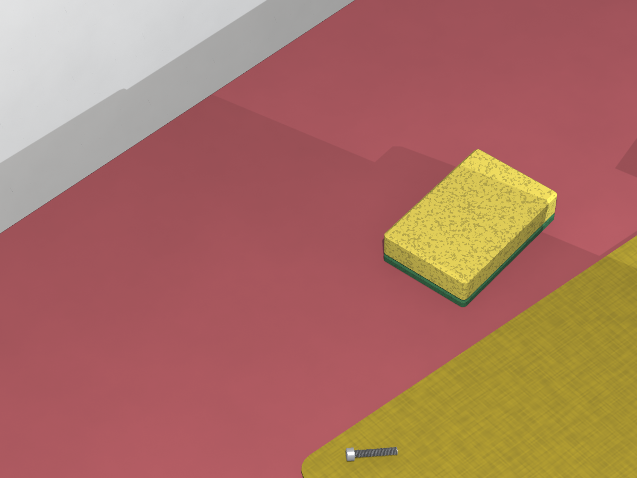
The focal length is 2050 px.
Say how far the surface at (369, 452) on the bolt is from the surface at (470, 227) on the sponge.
18 cm
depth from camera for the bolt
120 cm
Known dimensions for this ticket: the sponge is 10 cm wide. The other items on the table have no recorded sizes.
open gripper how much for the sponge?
10 cm
